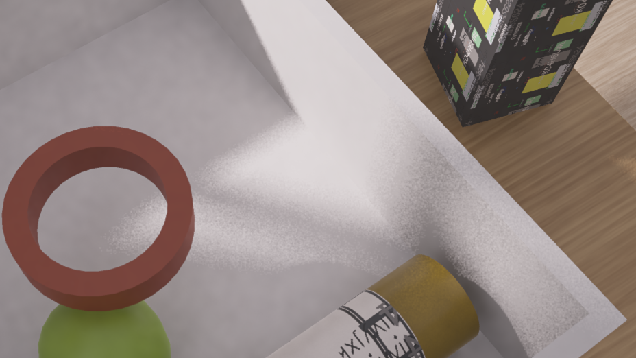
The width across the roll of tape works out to 0.102m.
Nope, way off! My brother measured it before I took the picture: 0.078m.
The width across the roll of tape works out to 0.078m.
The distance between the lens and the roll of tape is 0.357m.
